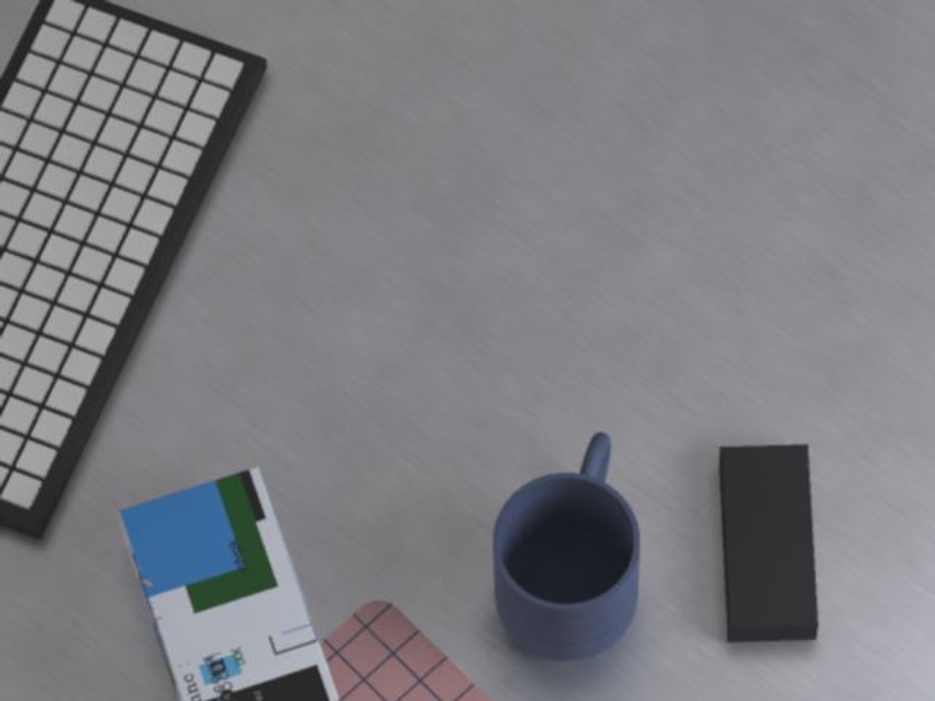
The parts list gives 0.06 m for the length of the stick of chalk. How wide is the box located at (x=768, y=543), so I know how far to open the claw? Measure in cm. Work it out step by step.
Depth ≈ 237.5 cm
Opposite edges: (722, 545), (812, 541)
Size in the image = √((812 - 722)² + (545 - 541)²) = 90 px
Focal length ≈ 4560 px
Physical size = depth · size in the image / focal length = 237.5 · 90 / 4560 = 4.7 cm
